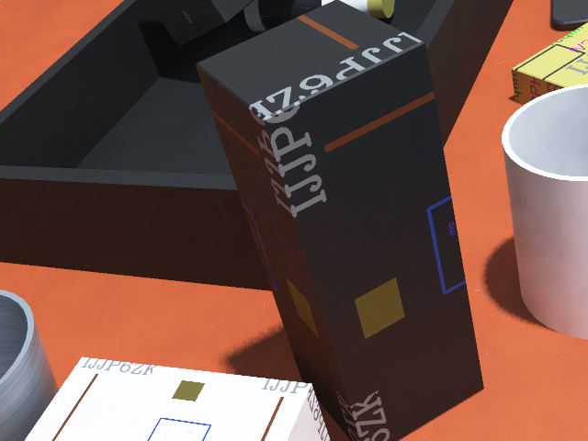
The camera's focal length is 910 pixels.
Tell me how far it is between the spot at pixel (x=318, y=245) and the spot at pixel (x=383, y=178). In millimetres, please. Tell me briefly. Roughly 36 millimeters in a straight line.
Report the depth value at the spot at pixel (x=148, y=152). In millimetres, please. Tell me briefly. The camera is 703 millimeters from the spot at pixel (x=148, y=152).
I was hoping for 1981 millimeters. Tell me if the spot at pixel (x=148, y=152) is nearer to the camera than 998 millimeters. yes
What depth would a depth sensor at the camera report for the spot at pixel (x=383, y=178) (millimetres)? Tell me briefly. 353 millimeters or so.
